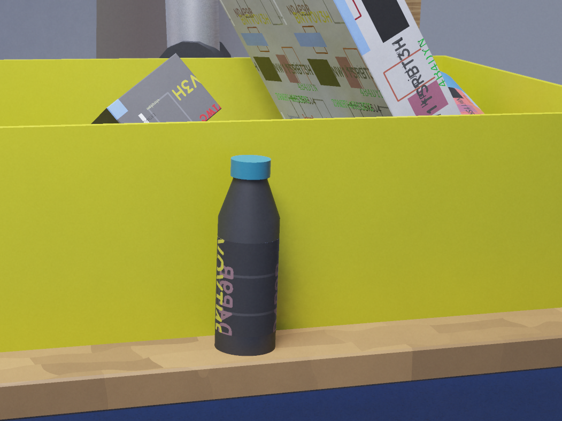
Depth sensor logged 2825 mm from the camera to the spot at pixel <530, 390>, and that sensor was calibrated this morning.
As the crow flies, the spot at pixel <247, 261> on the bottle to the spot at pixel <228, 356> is 75 mm.
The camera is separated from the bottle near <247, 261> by 988 mm.
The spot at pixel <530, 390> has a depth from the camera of 2825 mm.
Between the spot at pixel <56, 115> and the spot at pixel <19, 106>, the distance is 40 mm.
